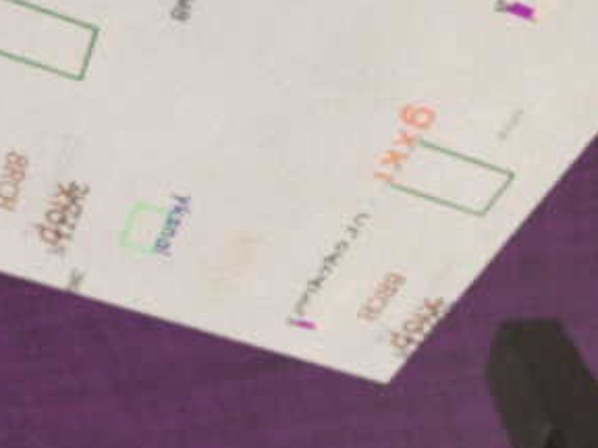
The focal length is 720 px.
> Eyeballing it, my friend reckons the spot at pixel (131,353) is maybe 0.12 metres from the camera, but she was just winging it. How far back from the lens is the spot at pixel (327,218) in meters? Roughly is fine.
0.23
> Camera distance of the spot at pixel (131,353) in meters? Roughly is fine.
0.26
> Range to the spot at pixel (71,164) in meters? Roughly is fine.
0.21
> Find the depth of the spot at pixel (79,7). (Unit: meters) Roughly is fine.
0.18
